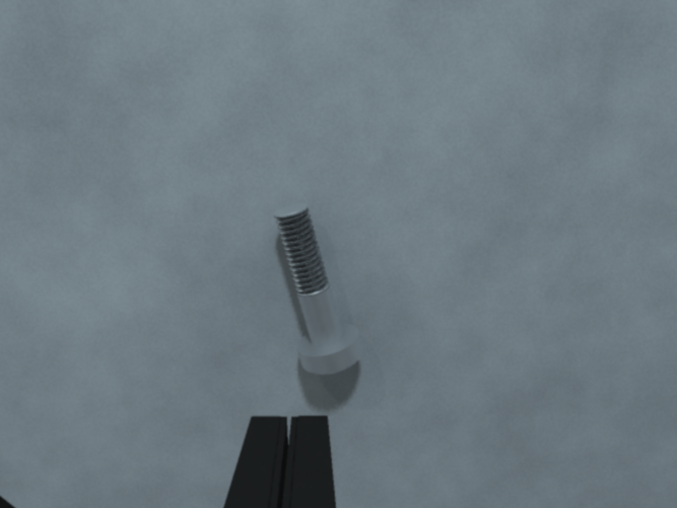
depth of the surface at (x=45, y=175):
20.8 cm
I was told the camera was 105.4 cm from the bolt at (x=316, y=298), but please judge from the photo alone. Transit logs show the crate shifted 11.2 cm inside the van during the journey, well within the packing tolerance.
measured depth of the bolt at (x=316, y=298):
20.7 cm
